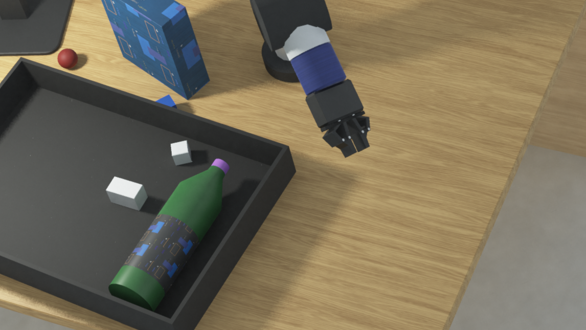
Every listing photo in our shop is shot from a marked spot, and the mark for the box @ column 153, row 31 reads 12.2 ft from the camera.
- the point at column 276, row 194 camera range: 11.9 ft
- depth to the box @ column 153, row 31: 12.2 ft
